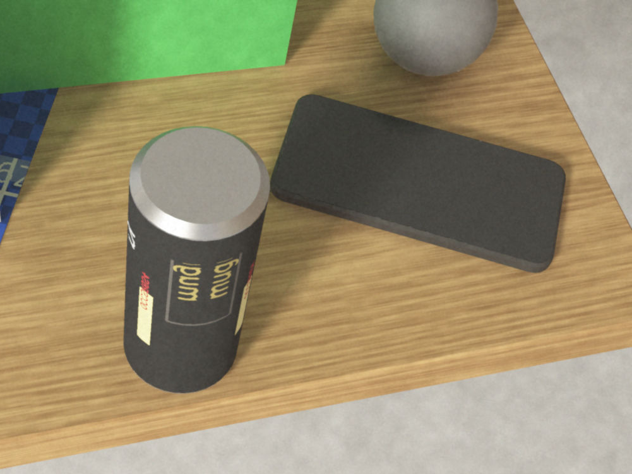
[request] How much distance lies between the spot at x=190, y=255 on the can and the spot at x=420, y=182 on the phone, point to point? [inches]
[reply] about 8.2 inches
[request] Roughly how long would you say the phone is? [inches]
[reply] about 5.8 inches
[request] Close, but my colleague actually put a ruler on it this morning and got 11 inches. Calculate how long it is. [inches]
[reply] 11 inches
